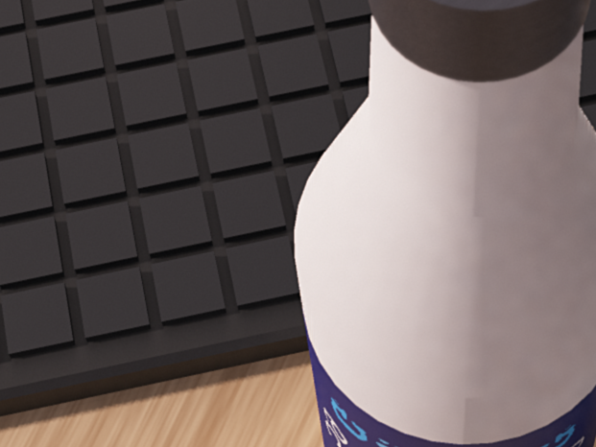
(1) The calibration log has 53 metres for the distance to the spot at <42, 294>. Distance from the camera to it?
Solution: I think there's been a mix-up: it looks like 0.437 metres, not 53 metres.
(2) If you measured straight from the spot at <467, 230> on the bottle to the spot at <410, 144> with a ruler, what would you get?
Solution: 0.02 metres.
